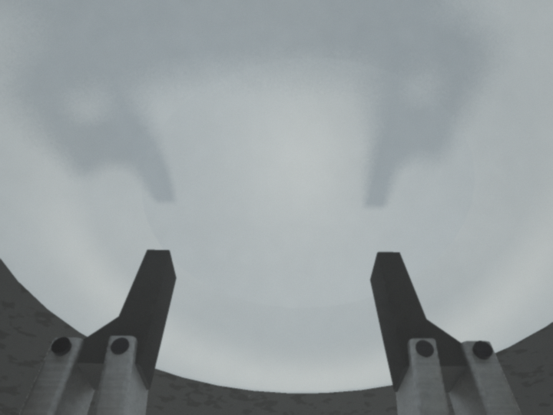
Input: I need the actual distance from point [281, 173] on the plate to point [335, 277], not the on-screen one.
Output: They're about 6.2cm apart.
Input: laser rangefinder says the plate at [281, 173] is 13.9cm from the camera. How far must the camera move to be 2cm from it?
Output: Going by the figure you gave, it's 11.9cm.
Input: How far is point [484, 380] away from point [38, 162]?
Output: Straight line: 13.5cm.
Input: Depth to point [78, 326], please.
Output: The camera is 16.8cm from point [78, 326].
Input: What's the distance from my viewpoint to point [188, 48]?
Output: The camera is 10.6cm from point [188, 48].
